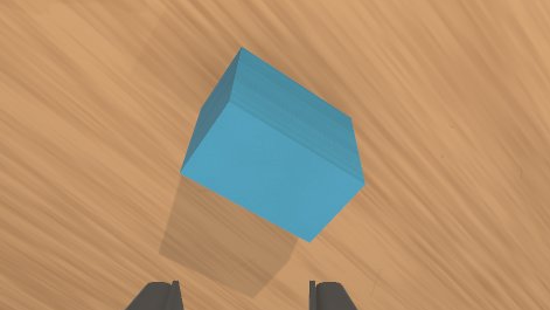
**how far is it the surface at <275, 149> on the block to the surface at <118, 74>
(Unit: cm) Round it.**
7 cm

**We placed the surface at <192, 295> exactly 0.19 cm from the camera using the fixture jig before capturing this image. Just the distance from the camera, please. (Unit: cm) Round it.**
Roughly 24 cm. The 0.19 cm figure must have the wrong number or unit.

